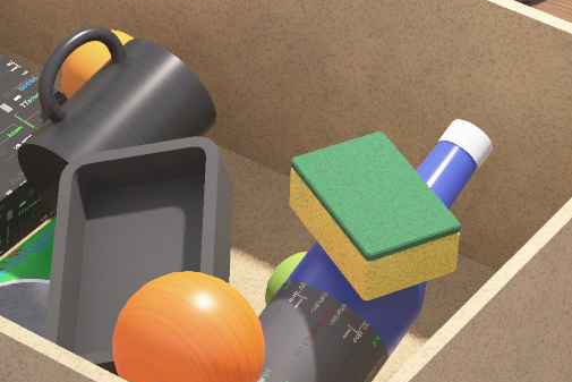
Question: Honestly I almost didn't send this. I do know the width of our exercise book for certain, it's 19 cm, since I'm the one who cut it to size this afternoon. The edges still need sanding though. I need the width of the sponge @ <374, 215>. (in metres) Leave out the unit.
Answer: 0.07

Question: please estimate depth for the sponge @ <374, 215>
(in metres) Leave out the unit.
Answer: 1.34

